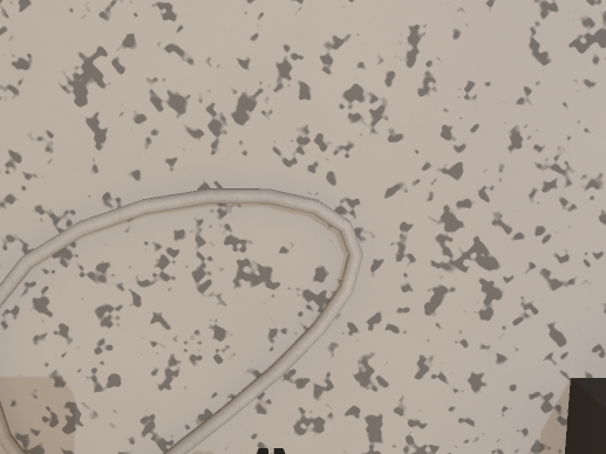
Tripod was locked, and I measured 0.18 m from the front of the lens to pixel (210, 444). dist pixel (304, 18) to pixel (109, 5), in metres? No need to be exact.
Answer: I get 0.05 m.
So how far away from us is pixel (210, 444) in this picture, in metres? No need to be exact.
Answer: It's 0.18 m away.
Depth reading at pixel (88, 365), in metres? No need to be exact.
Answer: 0.17 m from the camera.
